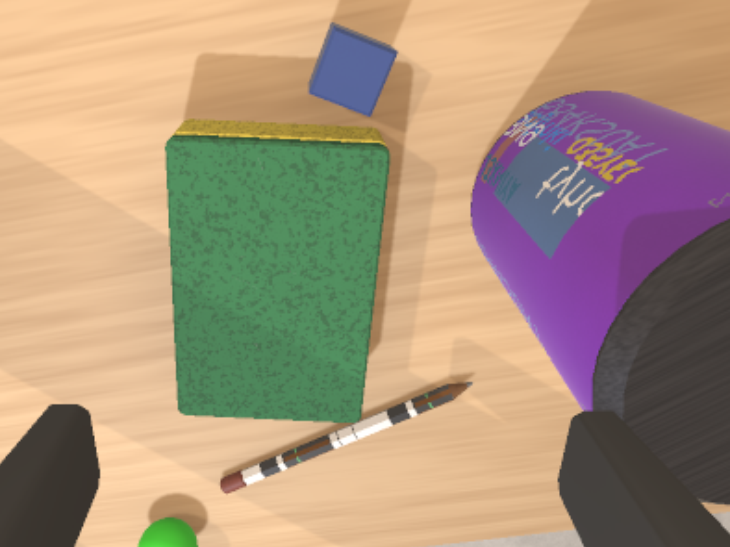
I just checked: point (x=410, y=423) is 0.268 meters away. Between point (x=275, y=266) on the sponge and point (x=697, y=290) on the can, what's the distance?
about 0.12 meters
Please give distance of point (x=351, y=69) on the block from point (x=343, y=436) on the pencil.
about 0.153 meters
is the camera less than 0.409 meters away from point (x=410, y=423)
yes
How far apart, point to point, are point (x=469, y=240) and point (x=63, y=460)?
about 0.174 meters
